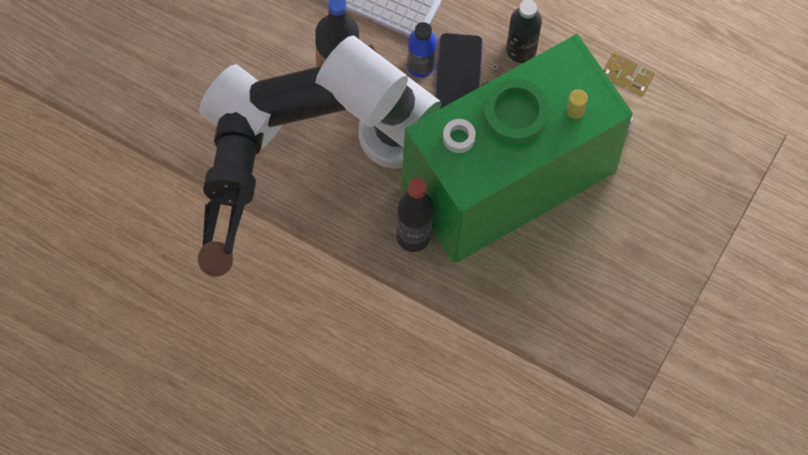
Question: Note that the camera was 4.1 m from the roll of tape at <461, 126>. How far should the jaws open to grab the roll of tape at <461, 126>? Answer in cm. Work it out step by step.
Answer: Distance from the camera ≈ 410.0 cm, as given
Edge pixels: (443, 135), (475, 135)
Size in pixels = 475 − 443 = 32 px
Focal length ≈ 2470 px
Real size = distance from the camera × size in pixels / focal length = 410.0 × 32 / 2470 = 5.3 cm
